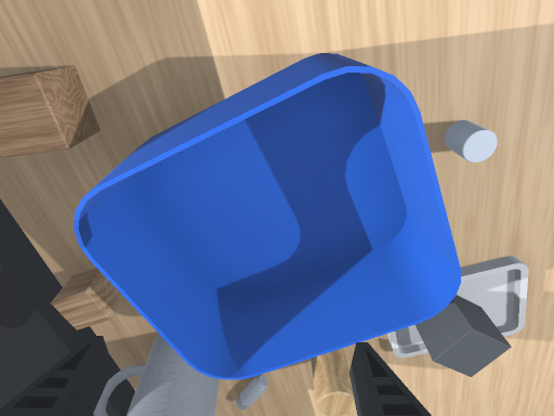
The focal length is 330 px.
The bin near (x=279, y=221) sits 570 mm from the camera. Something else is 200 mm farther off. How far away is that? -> 770 mm.
